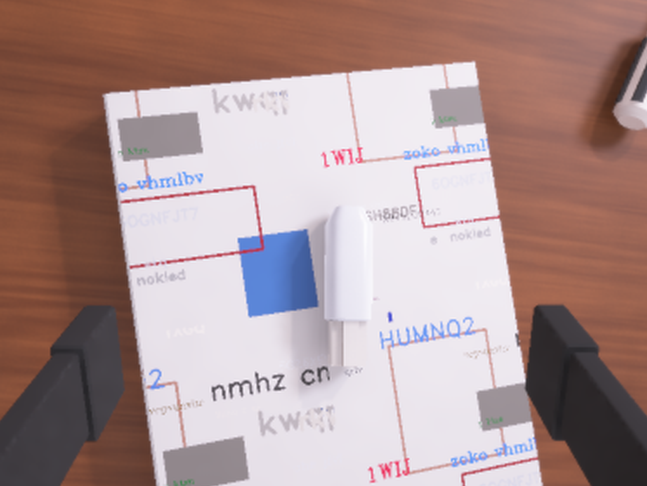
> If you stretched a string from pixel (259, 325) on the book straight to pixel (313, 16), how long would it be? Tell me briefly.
Estimated: 4.7 inches.
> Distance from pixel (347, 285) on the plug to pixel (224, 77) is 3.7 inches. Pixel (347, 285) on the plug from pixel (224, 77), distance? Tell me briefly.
From what you told me, 3.7 inches.
